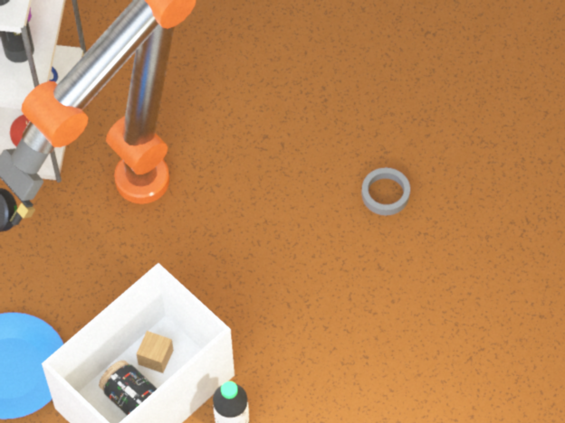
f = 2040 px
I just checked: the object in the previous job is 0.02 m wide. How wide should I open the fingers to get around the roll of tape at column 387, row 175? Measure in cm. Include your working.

Depth ≈ 426.2 cm
Opposite edges: (362, 191), (409, 191)
Apparent size = 409 - 362 = 47 px
Actual size = depth · apparent size / focal length = 426.2 · 47 / 2040 = 9.8 cm
